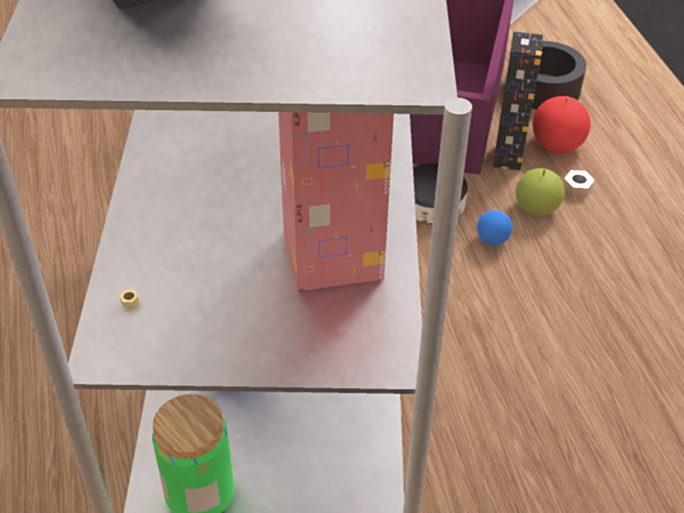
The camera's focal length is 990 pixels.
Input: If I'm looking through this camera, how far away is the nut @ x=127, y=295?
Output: 793 millimeters
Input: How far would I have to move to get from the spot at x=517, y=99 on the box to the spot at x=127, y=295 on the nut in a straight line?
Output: 634 millimeters
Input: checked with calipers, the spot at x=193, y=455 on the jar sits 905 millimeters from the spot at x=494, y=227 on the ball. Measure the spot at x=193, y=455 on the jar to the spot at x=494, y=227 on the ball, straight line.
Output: 905 millimeters
